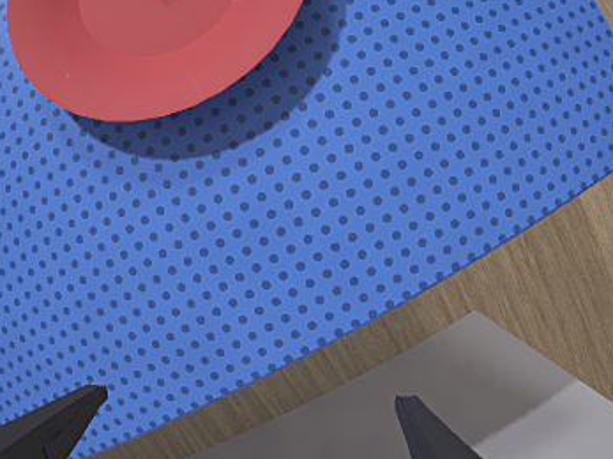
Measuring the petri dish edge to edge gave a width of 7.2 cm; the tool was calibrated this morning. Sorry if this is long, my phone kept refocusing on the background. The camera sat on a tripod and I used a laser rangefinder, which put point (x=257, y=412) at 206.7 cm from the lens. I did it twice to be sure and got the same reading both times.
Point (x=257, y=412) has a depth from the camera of 206.7 cm.
